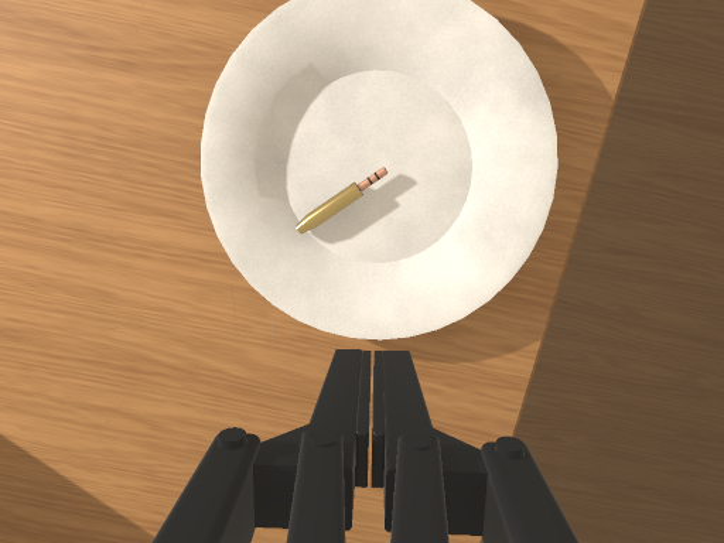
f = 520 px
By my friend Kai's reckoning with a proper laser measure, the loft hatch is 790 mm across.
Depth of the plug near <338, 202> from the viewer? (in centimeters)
Estimated at 22 cm.

